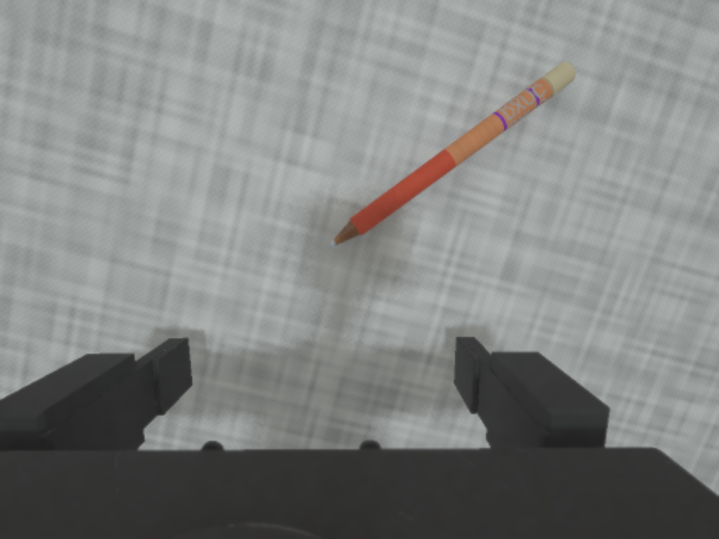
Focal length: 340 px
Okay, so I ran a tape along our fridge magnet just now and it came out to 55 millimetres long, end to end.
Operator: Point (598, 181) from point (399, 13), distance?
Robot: 114 millimetres
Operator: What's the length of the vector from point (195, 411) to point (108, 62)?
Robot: 156 millimetres
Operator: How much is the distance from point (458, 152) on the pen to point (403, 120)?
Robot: 28 millimetres
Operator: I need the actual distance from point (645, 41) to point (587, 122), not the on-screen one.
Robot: 40 millimetres
